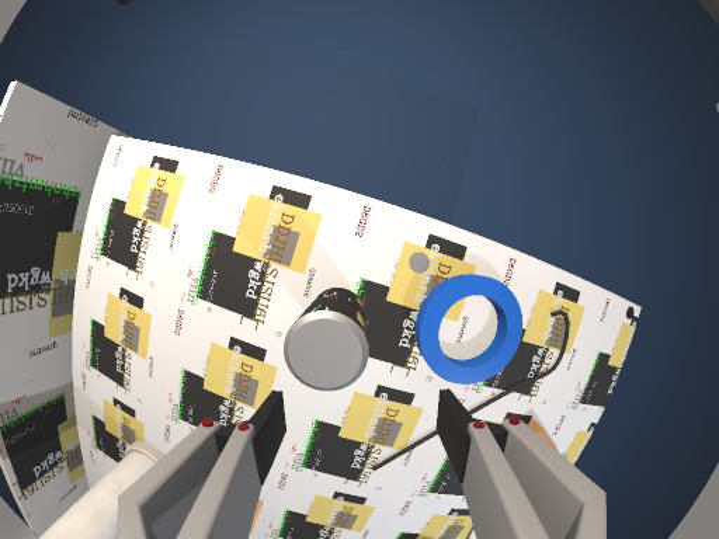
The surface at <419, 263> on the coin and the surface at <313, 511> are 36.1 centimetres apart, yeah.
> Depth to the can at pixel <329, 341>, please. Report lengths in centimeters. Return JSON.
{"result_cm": 17.9}
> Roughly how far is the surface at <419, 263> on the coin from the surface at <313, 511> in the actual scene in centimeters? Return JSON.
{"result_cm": 36.1}
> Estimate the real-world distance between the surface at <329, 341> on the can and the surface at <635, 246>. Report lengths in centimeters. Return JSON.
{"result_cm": 157.8}
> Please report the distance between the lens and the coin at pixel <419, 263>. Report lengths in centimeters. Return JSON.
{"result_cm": 30.9}
